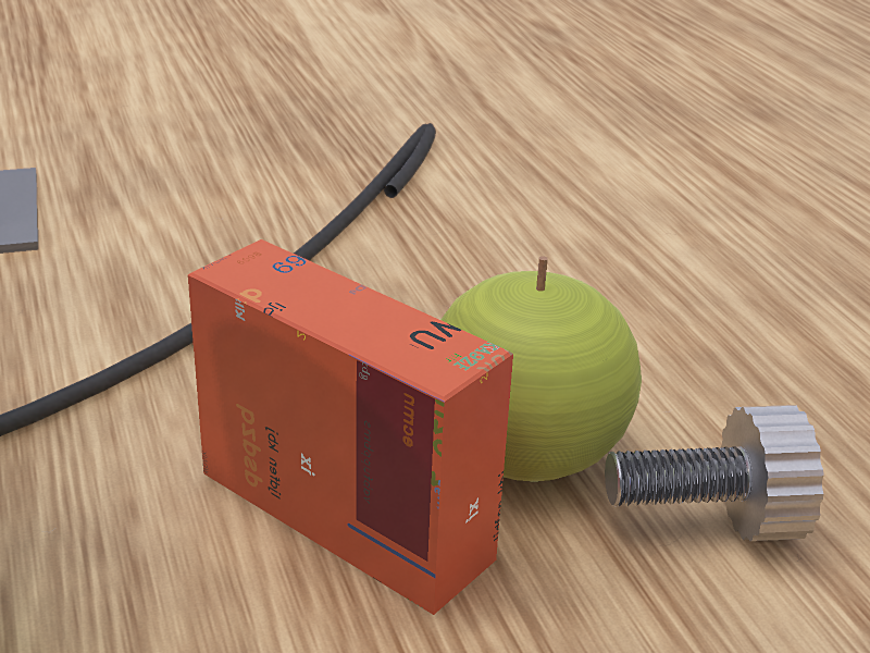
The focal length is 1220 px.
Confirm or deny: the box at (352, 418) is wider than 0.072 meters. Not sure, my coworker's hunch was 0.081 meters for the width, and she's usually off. Yes.
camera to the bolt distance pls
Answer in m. 0.345 meters.
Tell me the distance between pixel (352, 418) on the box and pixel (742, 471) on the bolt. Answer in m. 0.114 meters.
